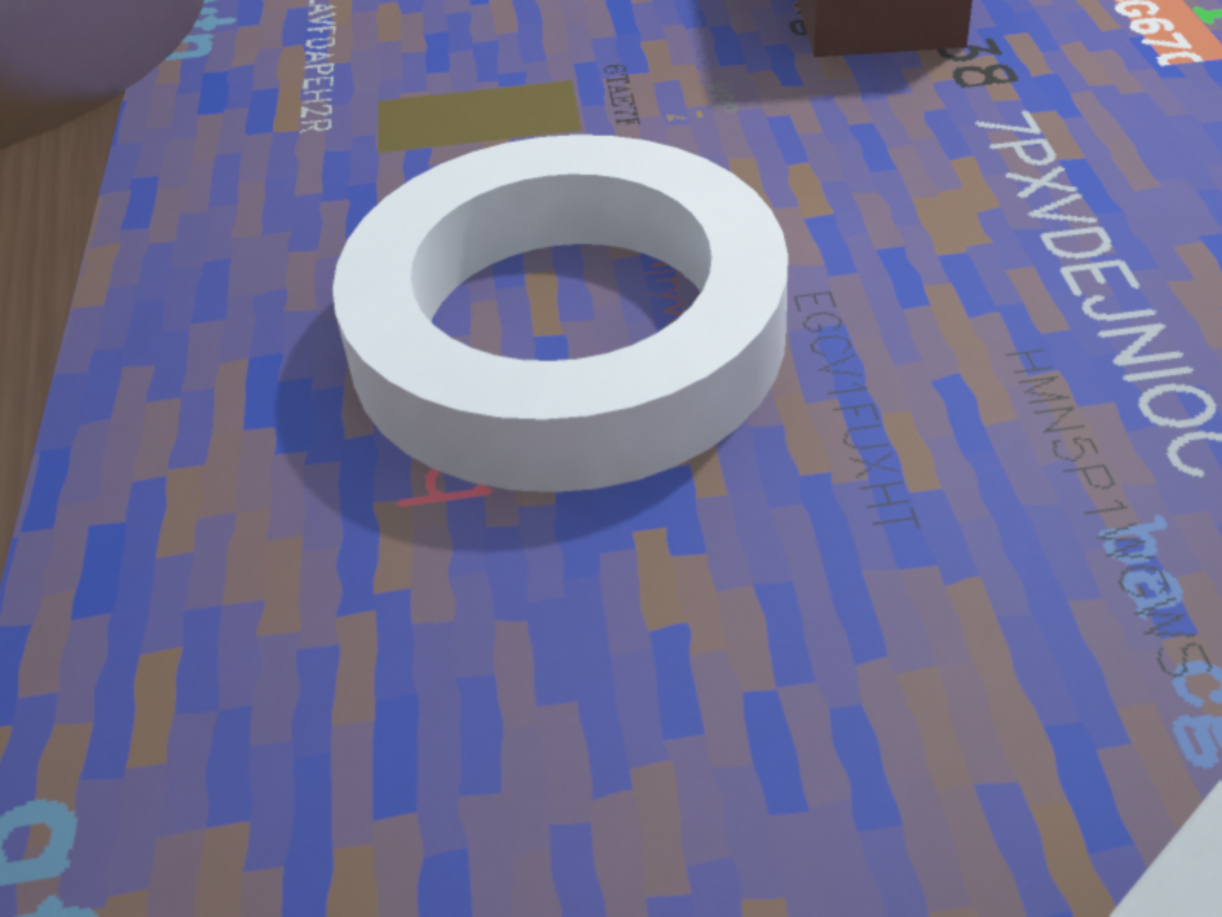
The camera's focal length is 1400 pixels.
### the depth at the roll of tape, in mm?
Estimated at 317 mm.

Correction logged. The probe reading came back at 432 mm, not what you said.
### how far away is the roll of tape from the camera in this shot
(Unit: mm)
432 mm, going by the figure you gave.

